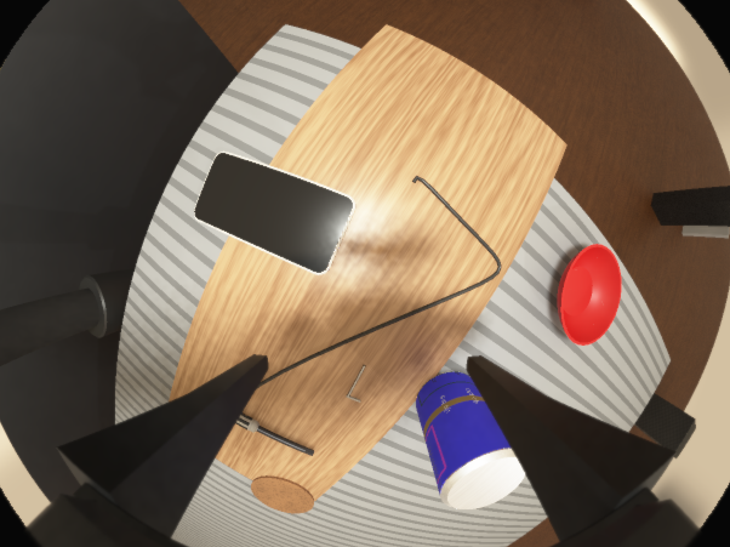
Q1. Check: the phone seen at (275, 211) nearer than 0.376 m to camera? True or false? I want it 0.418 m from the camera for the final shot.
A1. True

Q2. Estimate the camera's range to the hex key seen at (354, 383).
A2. 0.236 m

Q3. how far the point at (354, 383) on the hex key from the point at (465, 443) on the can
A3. 0.125 m

